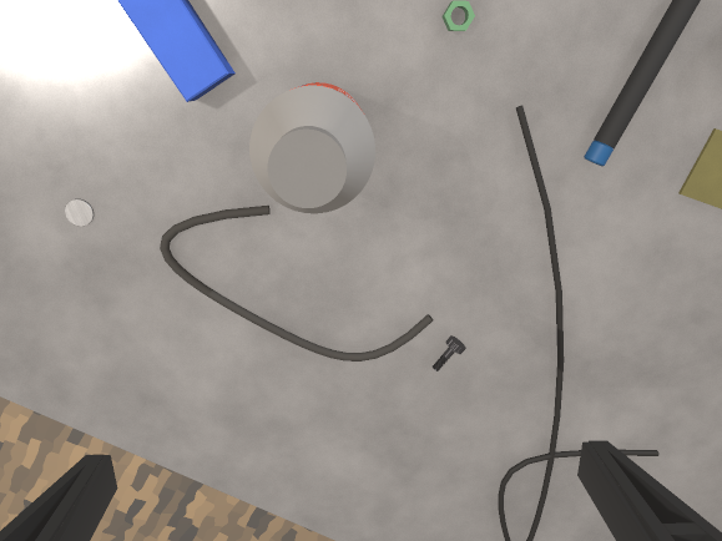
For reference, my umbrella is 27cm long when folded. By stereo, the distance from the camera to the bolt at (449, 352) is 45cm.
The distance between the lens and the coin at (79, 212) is 40cm.
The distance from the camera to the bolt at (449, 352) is 45cm.
